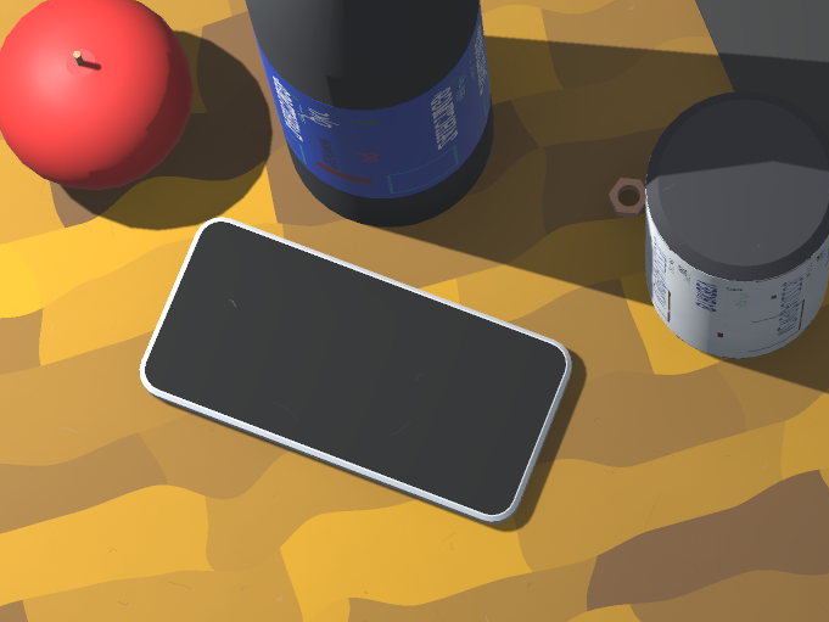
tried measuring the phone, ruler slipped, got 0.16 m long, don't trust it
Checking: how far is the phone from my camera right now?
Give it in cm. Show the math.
Physical span ≈ 14.5 cm
Opposite edges: (169, 298), (544, 441)
Span in pixels = √((544 - 169)² + (441 - 298)²) = 401 px
Focal length ≈ 4260 px
Distance = focal length · physical span / span in pixels = 4260 · 14.5 / 401 = 154.0 cm
